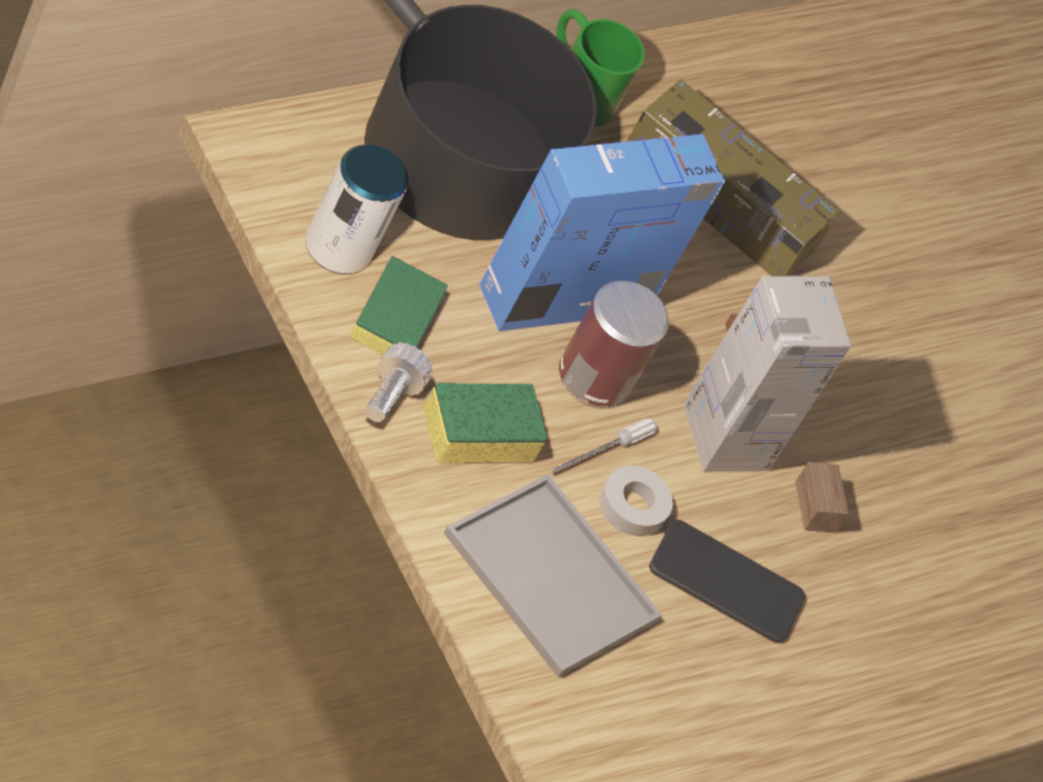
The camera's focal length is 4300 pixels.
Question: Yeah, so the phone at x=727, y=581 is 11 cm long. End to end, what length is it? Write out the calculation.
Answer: Real span = 11.0 cm, as given
So the length is 11.0 cm.
